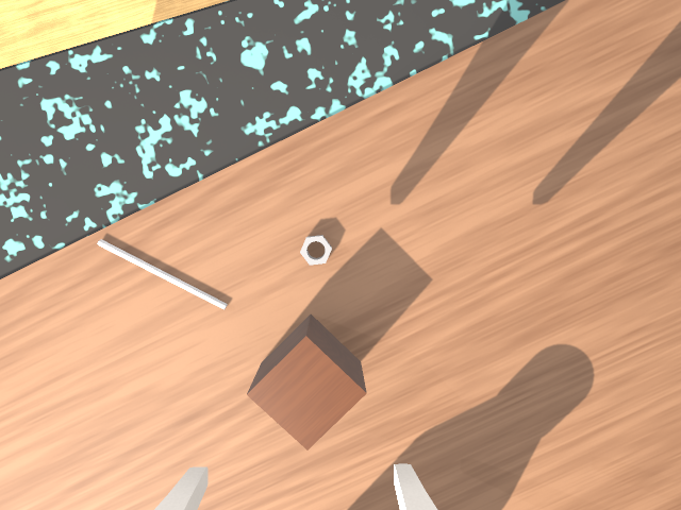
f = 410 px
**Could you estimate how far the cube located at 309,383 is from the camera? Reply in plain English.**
The depth of the cube located at 309,383 is 16.4 cm.

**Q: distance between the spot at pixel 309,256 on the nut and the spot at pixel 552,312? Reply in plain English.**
The straight-line distance between the spot at pixel 309,256 on the nut and the spot at pixel 552,312 is 12.2 cm.

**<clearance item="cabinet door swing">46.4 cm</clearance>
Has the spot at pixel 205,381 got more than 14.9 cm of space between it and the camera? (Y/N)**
Y

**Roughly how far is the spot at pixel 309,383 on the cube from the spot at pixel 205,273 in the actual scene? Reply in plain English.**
Straight-line distance, the spot at pixel 309,383 on the cube to the spot at pixel 205,273: 7.3 cm.

